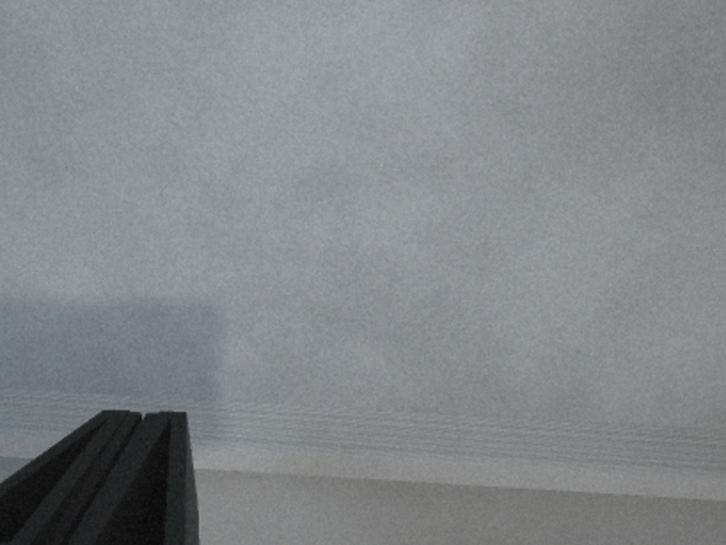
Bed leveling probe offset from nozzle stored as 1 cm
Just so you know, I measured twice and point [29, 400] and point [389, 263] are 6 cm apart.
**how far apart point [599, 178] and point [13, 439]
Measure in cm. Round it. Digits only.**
9

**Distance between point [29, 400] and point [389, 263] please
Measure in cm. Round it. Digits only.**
6

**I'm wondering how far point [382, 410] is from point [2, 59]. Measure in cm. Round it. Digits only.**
7

